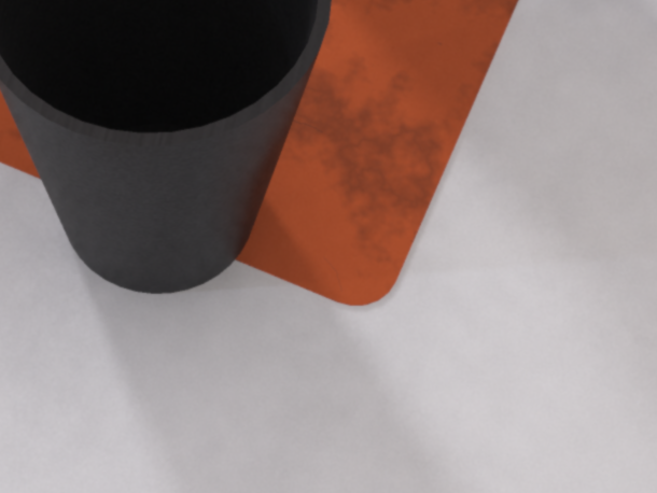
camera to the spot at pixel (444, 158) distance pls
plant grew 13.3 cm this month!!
41.9 cm
